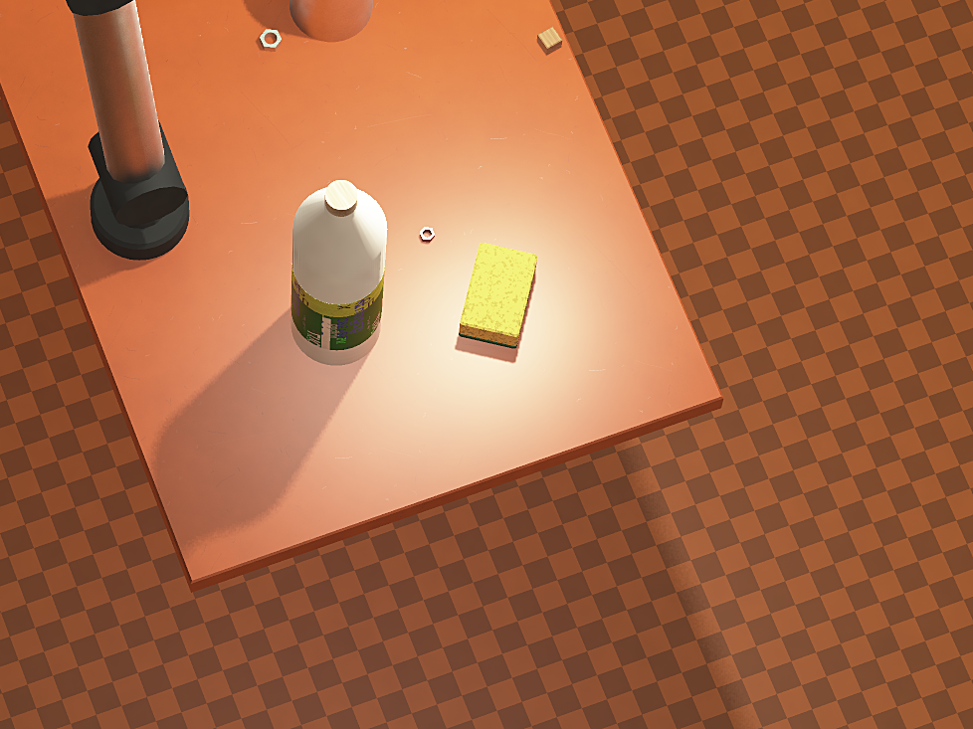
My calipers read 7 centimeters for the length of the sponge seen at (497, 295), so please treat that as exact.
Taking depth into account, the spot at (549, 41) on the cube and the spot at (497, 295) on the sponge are 21 centimeters apart.
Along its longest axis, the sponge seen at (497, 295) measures 7 centimeters.
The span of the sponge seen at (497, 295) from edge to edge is 4 centimeters.
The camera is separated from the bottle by 328 centimeters.
